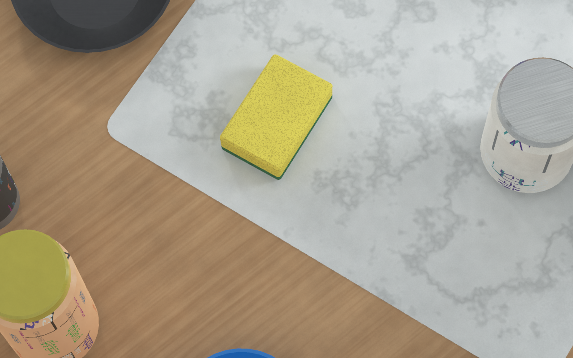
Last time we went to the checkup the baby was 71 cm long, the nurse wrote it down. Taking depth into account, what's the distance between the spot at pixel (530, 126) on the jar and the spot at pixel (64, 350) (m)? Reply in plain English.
Measured point to point, the spot at pixel (530, 126) on the jar and the spot at pixel (64, 350) are 0.41 m apart.
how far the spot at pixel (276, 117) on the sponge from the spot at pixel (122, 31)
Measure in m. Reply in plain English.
The direct distance between the spot at pixel (276, 117) on the sponge and the spot at pixel (122, 31) works out to 0.16 m.
